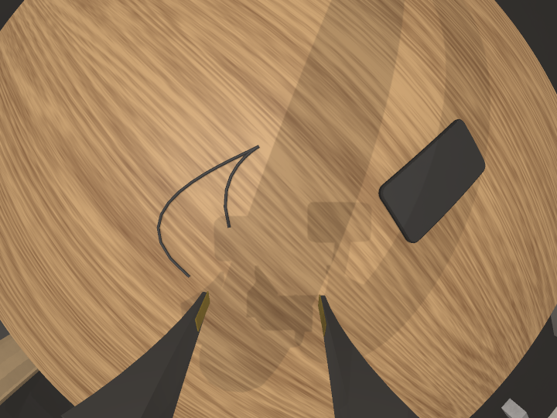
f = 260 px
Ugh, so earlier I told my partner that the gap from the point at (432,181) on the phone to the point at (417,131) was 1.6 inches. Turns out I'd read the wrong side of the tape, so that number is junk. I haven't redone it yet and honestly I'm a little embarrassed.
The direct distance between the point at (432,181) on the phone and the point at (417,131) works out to 2.2 inches.
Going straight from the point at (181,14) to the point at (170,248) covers 10.2 inches.
